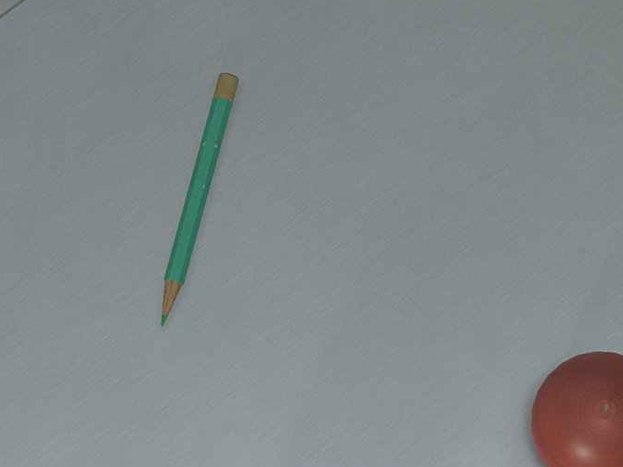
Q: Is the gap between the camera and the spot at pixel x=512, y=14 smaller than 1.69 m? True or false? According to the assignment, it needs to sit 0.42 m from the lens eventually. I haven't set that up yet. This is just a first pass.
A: False
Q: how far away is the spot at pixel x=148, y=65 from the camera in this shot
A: 2.58 m
